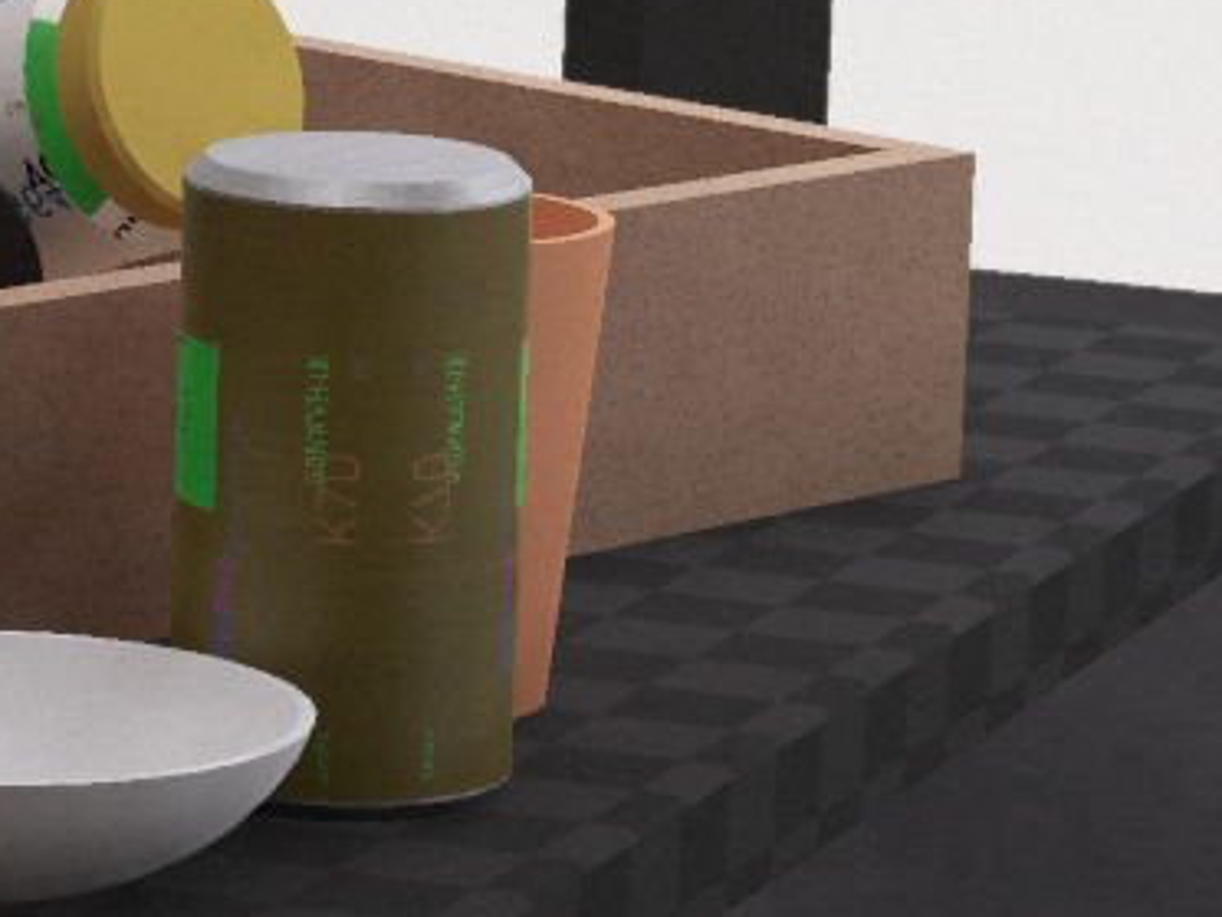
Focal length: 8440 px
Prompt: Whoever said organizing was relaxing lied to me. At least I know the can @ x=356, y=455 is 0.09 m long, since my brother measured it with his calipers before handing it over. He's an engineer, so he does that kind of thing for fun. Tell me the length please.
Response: 0.09 m.

